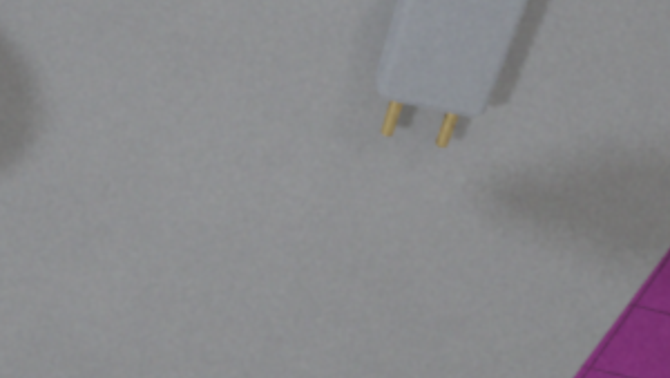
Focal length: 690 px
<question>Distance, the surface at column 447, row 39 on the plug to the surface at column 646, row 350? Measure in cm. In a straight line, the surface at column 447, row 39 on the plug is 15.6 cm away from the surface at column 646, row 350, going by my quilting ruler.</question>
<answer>15.6 cm</answer>
